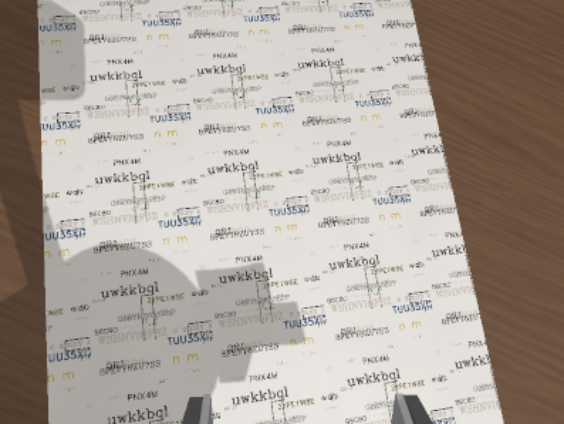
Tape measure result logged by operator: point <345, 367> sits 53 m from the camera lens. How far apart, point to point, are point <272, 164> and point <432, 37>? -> 0.125 m
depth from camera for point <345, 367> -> Roughly 0.229 m. The 53 m figure must have the wrong number or unit.
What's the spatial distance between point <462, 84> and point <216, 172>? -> 0.151 m
